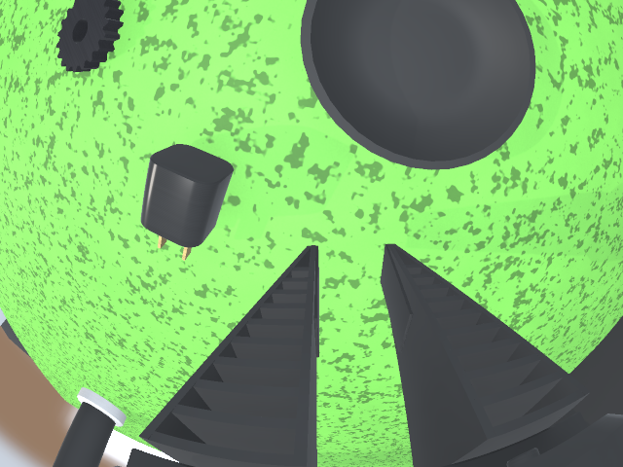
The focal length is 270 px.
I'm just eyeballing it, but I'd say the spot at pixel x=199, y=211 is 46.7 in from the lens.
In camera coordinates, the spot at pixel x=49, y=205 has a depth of 4.7 in.
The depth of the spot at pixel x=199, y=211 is 3.4 in.
